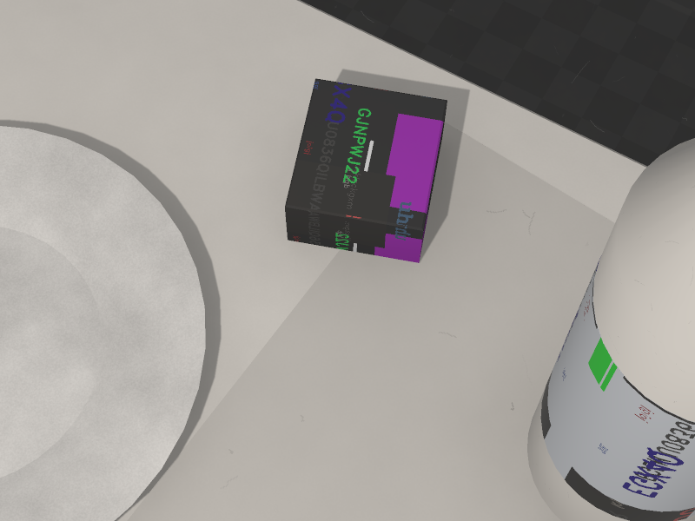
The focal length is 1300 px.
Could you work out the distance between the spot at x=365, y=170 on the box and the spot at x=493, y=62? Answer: Roughly 89.7 cm
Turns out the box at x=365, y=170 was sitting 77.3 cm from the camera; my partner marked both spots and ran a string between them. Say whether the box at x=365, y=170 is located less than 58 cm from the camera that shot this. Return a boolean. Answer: False
